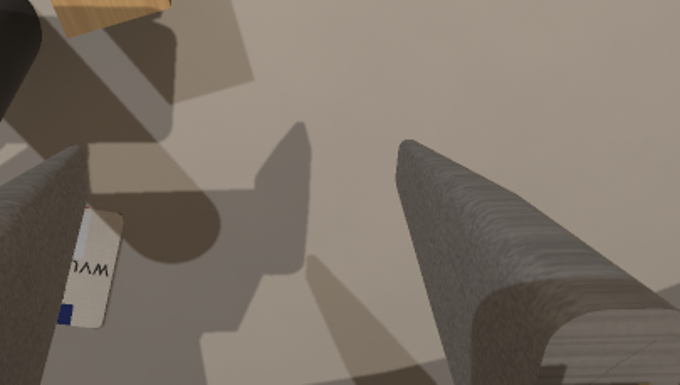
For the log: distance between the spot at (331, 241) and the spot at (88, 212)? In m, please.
about 0.087 m
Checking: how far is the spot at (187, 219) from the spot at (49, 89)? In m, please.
about 0.065 m
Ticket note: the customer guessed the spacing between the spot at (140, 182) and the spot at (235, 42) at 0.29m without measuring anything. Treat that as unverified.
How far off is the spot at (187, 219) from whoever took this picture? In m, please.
about 0.22 m
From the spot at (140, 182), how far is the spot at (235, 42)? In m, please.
about 0.058 m
